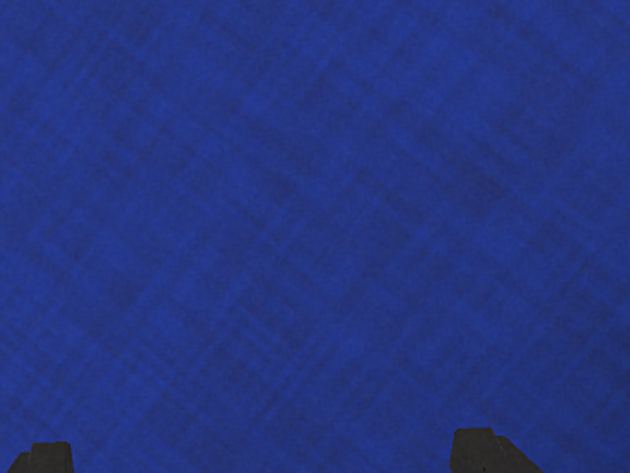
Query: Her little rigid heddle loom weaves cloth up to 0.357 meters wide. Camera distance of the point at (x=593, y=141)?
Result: About 0.256 meters
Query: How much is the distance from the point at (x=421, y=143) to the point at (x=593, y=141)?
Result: About 0.049 meters
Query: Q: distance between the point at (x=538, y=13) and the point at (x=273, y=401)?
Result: About 0.141 meters
